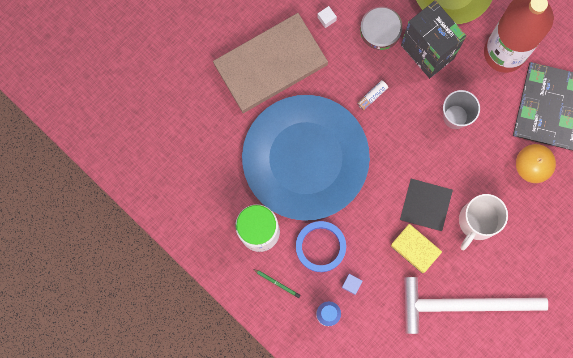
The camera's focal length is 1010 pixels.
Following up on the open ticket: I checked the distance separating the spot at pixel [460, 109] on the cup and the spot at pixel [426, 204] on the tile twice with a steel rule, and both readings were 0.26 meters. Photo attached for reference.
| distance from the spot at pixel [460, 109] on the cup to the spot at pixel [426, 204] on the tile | 0.26 meters |
